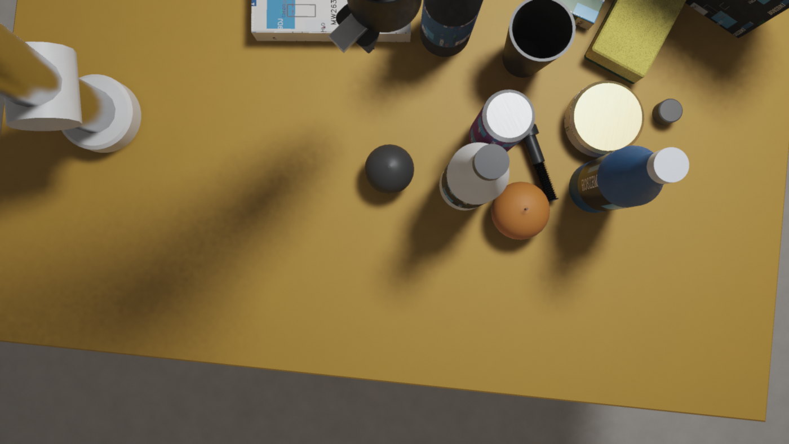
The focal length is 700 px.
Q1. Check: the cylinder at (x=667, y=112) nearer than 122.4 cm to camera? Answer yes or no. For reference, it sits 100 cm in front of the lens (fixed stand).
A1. yes

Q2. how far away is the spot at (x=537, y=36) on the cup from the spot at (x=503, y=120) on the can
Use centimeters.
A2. 21.2 cm

